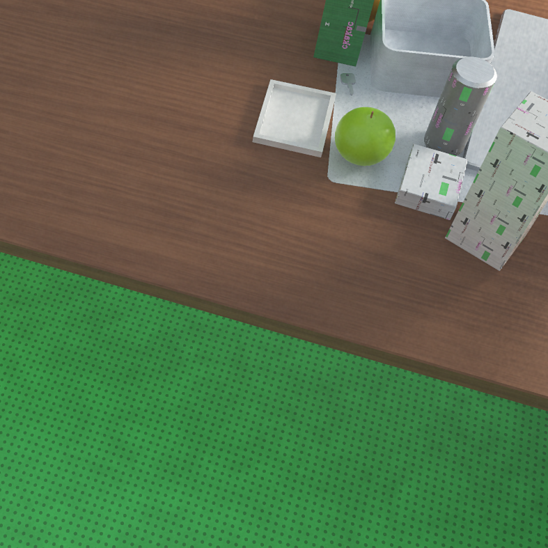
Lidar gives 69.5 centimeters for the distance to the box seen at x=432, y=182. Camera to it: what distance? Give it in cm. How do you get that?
Distance from the camera ≈ 69.5 cm (as stated)
No estimate is needed, so the answer is 69.5 cm.
